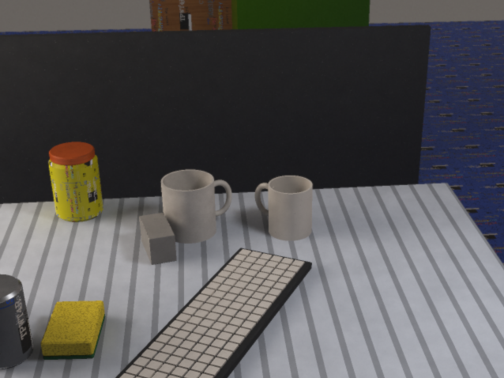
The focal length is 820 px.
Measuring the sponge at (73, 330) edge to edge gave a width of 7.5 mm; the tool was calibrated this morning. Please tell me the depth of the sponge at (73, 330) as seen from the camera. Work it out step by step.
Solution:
7.5 mm can't be right, so I'll go by the picture.
Real span ~ 7.5 cm
Edge pixels: (46, 330), (101, 330)
Apparent span = 101 - 46 = 55 px
Depth = focal length * real span / apparent span = 820 * 7.5 / 55 = 111.8 cm
